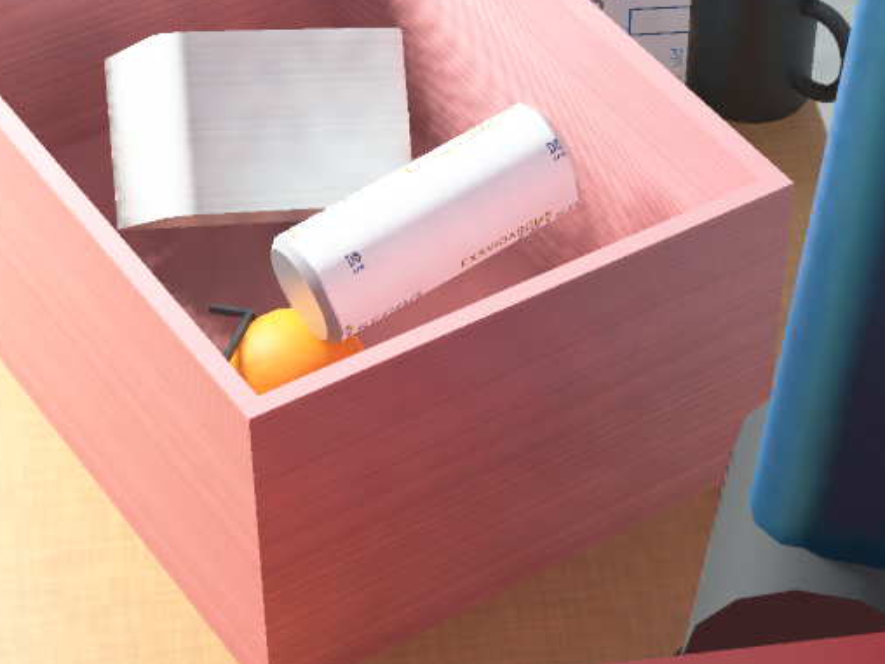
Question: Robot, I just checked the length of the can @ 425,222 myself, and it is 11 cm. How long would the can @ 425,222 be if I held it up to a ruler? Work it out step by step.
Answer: Actual size ≈ 11.0 cm (your figure)
There's nothing to calculate: the length is 11.0 cm.
